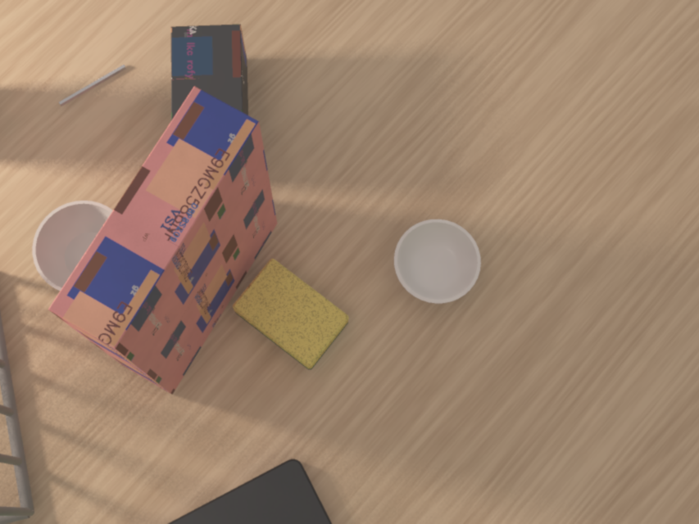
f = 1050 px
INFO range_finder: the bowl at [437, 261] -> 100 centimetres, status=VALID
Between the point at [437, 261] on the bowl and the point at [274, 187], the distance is 17 centimetres.
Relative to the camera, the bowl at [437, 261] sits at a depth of 100 centimetres.
